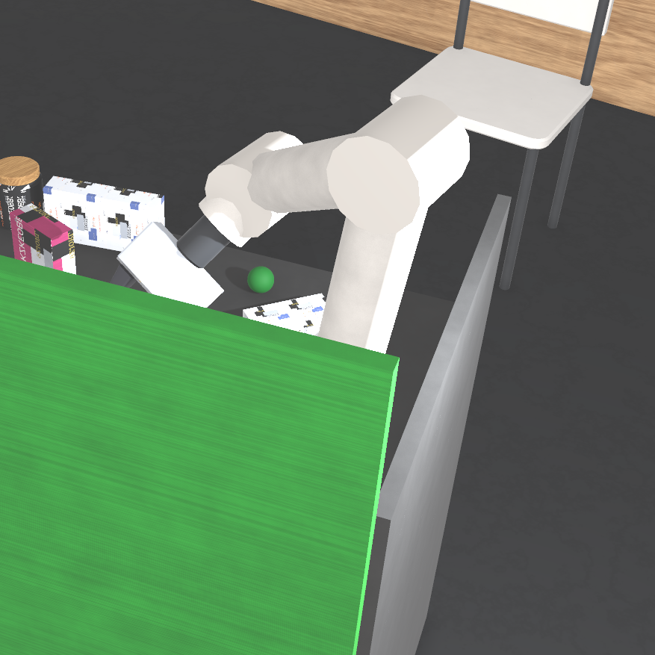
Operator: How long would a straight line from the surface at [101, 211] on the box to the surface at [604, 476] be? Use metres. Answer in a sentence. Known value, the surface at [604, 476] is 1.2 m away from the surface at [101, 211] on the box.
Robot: Between the surface at [101, 211] on the box and the surface at [604, 476], the distance is 1.2 m.
